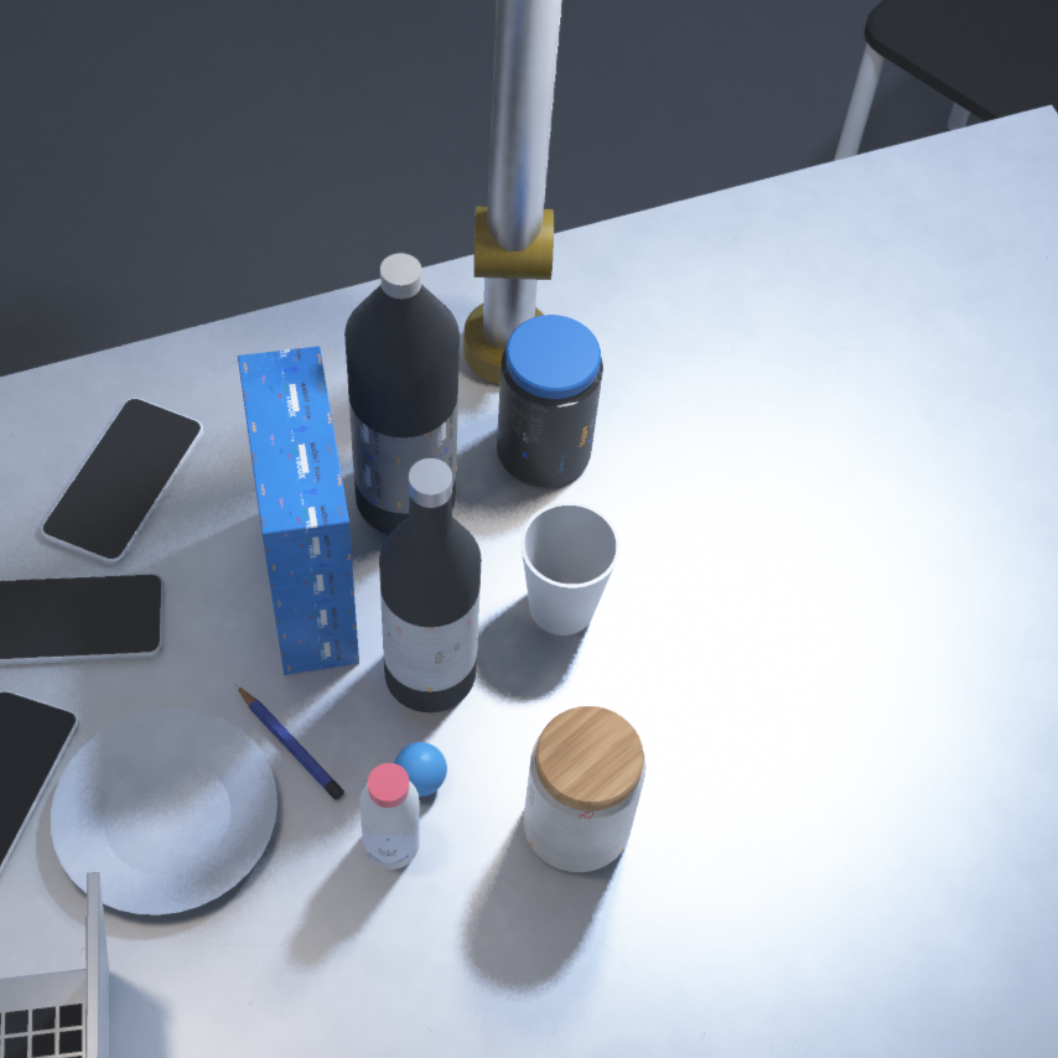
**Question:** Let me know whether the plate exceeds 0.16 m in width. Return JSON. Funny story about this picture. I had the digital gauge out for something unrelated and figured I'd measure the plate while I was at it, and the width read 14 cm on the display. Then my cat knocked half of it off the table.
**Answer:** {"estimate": false}

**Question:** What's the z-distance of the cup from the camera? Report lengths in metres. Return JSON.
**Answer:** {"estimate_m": 1.25}

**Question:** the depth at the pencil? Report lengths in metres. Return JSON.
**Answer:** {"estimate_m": 1.17}

